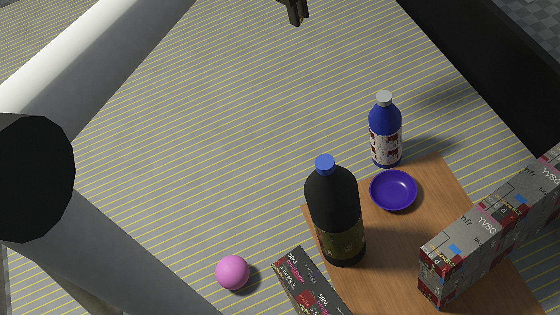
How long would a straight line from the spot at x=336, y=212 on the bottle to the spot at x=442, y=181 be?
approx. 35.2 cm

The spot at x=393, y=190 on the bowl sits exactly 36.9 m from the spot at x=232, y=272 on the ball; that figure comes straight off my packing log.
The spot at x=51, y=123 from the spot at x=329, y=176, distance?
approx. 52.8 cm

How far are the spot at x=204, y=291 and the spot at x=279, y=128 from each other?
approx. 41.3 cm

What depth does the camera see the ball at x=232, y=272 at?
approx. 98.7 cm

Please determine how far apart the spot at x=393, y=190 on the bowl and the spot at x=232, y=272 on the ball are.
36.9 m can't be right. It looks like about 36.9 cm.

